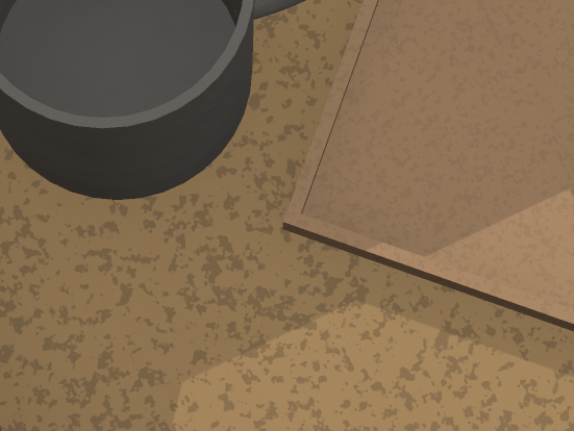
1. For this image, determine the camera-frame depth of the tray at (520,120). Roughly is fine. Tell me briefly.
Depth: 84 centimeters.
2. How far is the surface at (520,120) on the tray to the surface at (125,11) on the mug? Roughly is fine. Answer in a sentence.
I get 13 centimeters.
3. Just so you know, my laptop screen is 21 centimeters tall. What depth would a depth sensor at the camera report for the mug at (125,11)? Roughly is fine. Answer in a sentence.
Its depth is about 84 centimeters.
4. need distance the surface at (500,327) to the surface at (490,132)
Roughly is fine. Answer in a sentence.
It's about 6 centimeters.
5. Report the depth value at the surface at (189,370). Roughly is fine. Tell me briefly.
Somewhere near 82 centimeters.
